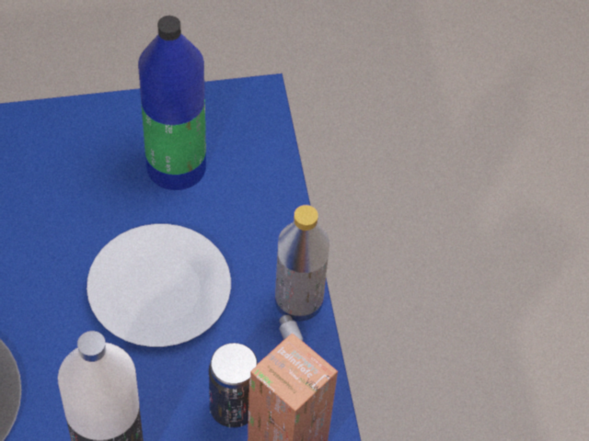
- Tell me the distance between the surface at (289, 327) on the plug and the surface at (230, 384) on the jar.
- 0.19 m.
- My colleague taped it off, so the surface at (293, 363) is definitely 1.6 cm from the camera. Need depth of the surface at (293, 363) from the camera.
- I think there's been a mix-up: it looks like 1.65 m, not 1.6 cm.
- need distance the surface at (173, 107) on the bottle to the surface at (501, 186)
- 1.21 m.
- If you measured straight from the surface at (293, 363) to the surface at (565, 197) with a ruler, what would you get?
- 1.39 m.
